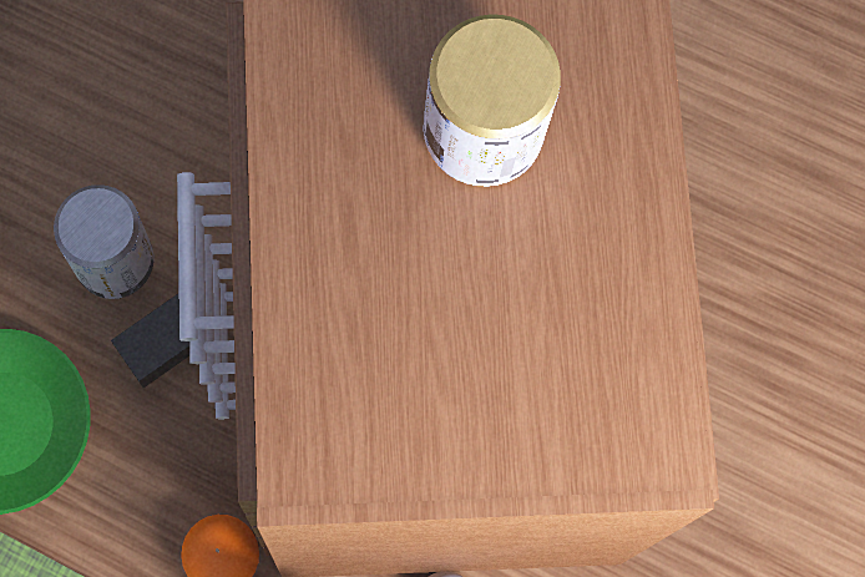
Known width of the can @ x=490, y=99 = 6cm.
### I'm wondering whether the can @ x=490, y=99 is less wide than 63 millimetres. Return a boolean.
true

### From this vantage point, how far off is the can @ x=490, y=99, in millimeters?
933

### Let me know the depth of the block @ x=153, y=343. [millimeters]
1327

